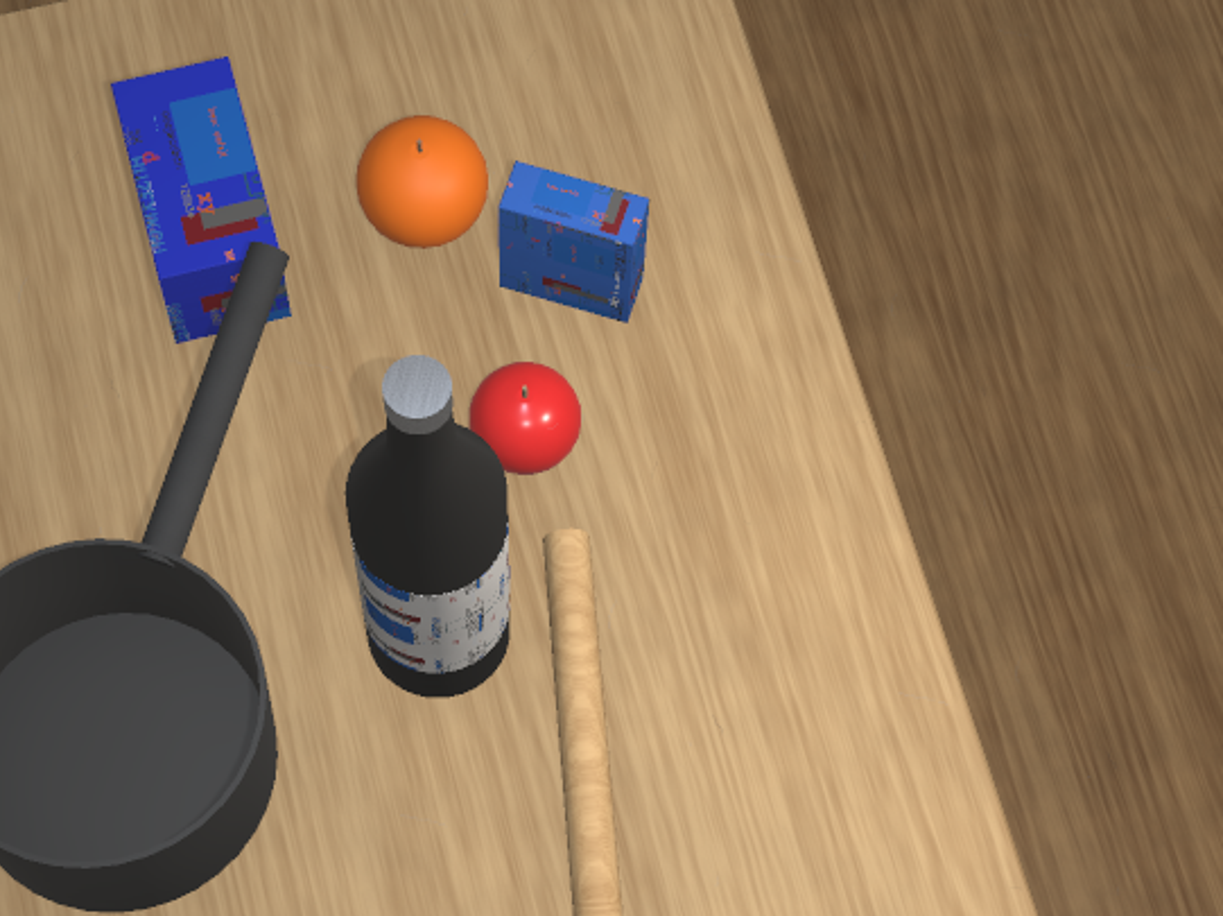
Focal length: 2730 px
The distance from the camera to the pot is 1.44 m.
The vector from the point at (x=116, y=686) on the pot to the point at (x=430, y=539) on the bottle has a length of 0.26 m.
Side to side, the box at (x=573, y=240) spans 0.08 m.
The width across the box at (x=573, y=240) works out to 0.08 m.
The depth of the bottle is 1.26 m.
